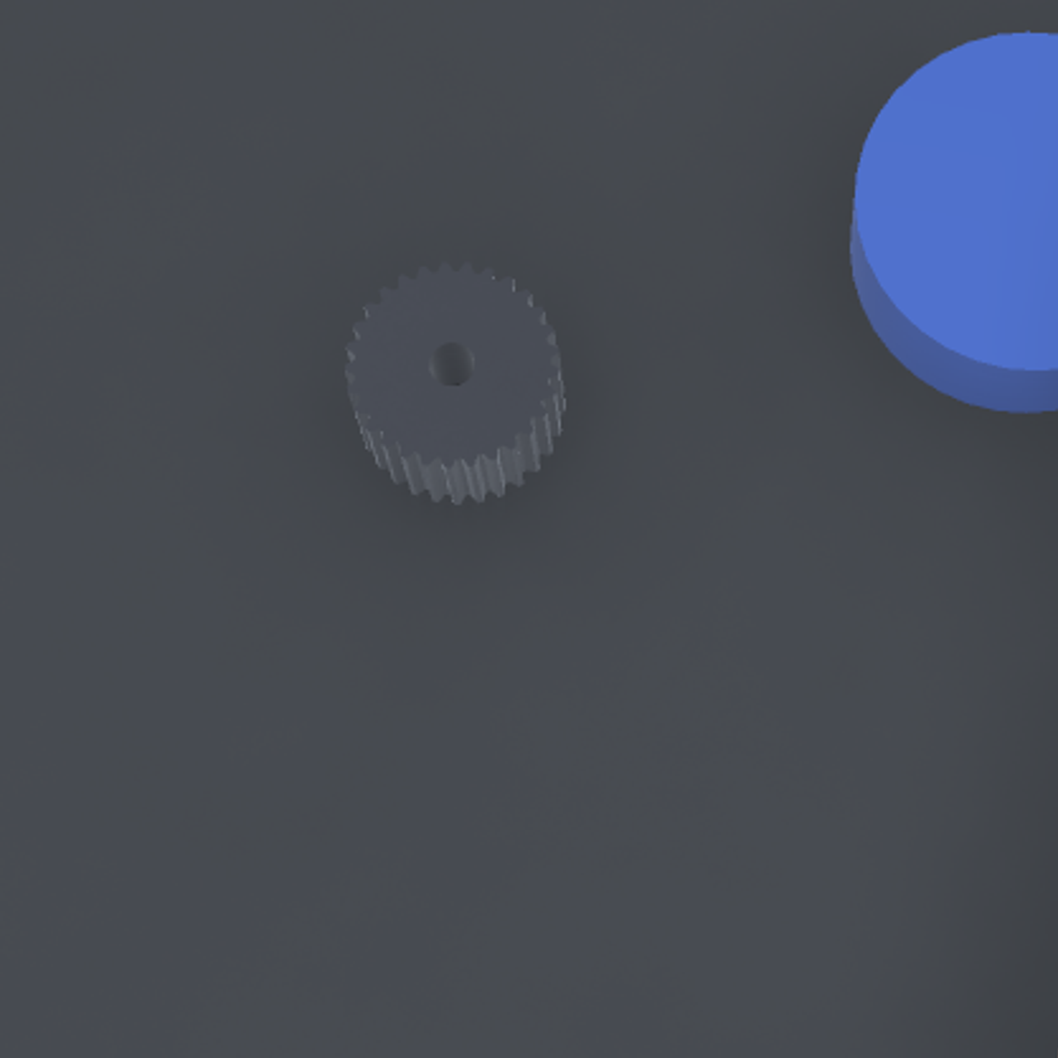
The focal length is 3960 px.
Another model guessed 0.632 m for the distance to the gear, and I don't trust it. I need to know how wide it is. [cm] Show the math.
Depth ≈ 64.3 cm
Opposite edges: (351, 396), (560, 368)
Size in pixels = √((560 − 351)² + (396 − 368)²) = 211 px
True size = depth × size in pixels ÷ focal length = 64.3 × 211 ÷ 3960 = 3.4 cm
